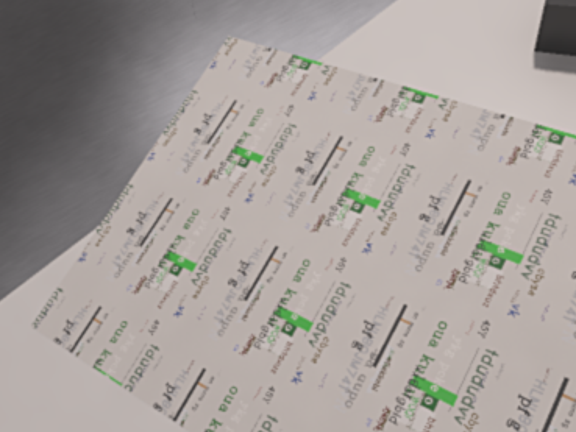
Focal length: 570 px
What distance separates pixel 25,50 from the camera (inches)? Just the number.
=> 16
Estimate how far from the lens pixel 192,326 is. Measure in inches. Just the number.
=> 11.1
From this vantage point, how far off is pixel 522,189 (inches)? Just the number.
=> 10.8
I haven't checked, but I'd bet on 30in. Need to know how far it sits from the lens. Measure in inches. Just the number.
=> 10.8
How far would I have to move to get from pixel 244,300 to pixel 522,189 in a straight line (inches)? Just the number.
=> 5.6
